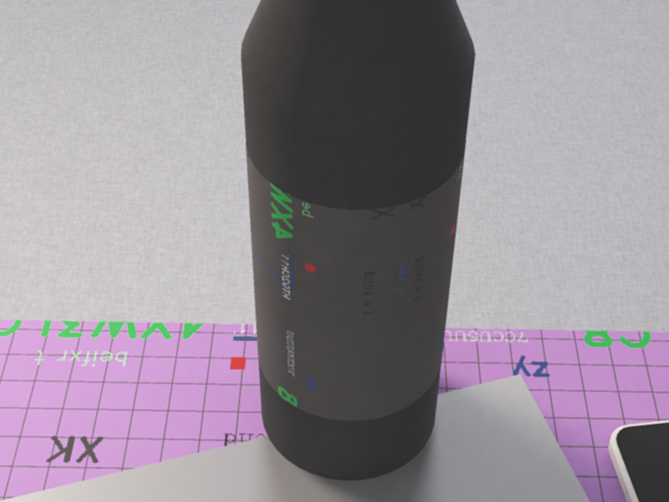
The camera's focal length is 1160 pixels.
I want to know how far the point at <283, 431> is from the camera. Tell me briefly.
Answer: Close to 18.6 inches.
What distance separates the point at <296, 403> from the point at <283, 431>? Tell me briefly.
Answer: About 1 inch apart.
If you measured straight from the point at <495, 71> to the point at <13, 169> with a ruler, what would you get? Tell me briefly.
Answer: I get 37.1 inches.
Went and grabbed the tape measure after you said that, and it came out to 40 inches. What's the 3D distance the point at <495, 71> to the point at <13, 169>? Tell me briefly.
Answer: I get 40 inches.
